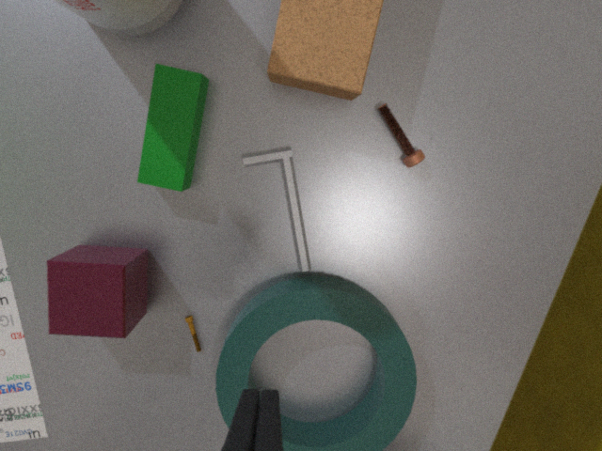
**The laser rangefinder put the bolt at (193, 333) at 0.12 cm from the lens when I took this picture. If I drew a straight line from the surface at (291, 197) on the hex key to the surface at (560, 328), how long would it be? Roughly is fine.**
66 cm

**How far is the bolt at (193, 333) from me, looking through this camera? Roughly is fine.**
About 28 cm, going by the photo. Is 0.12 cm a typo?

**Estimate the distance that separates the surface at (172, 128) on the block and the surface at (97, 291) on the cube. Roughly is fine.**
9 cm

